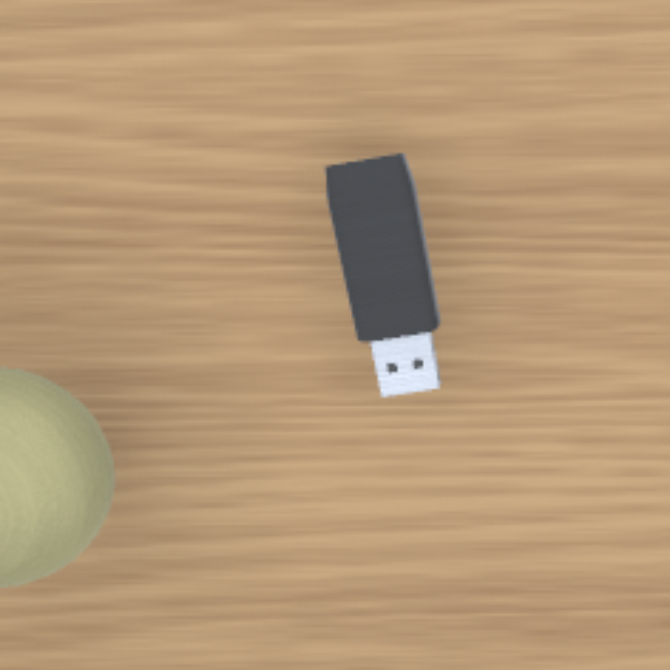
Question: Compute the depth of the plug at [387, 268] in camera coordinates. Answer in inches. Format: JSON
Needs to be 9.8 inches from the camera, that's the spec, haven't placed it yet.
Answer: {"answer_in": 7.8}

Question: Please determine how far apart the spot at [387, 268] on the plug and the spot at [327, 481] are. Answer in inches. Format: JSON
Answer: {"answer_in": 2}

